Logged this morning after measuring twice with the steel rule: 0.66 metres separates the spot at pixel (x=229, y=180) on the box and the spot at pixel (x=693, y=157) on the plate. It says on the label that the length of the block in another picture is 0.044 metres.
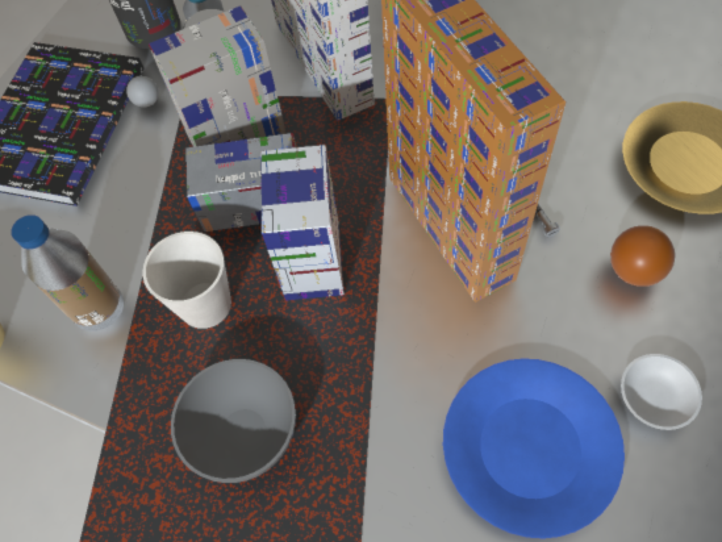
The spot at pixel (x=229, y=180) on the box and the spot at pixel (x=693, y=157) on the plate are 0.66 metres apart.
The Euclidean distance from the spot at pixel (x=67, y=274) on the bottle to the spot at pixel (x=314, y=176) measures 0.308 metres.
